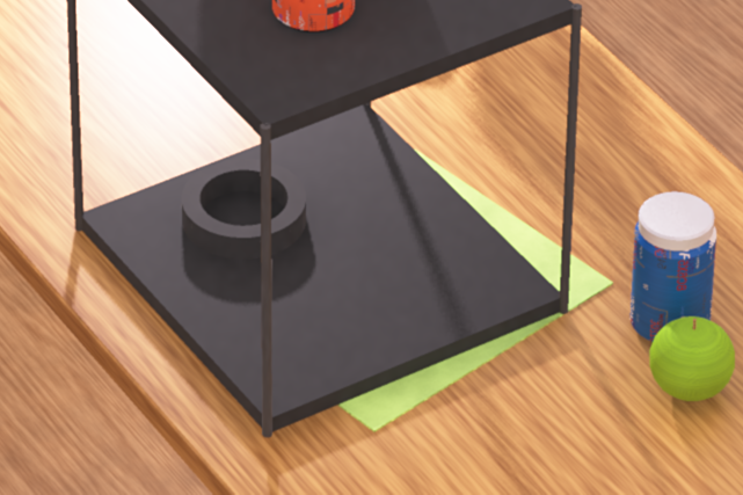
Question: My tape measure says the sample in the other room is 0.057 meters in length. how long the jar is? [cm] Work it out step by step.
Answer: Distance from the camera ≈ 391.5 cm
Endpoints: (670, 321), (677, 193)
Span in the image = √((677 - 670)² + (321 - 193)²) = 128 px
Focal length ≈ 4690 px
Physical span = distance from the camera · span in the image / focal length = 391.5 · 128 / 4690 = 10.7 cm
